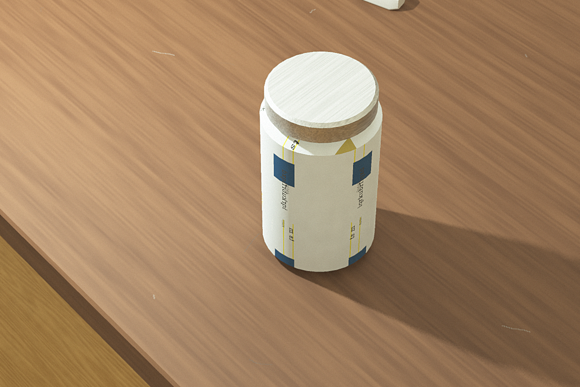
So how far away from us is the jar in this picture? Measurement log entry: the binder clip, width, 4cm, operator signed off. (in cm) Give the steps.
Actual span ≈ 6.7 cm
Endpoints: (261, 161), (379, 161)
Span in pixels = 379 - 261 = 118 px
Focal length ≈ 1300 px
Depth = focal length · actual span / span in pixels = 1300 · 6.7 / 118 = 73.8 cm
